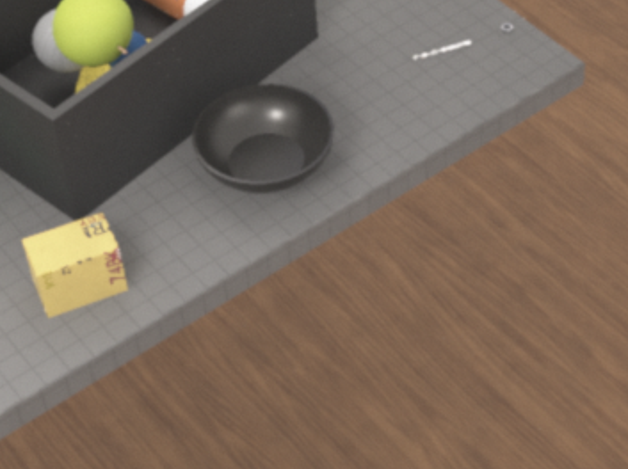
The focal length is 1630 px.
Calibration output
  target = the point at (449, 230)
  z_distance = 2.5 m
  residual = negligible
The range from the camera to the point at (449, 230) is 2.5 m.
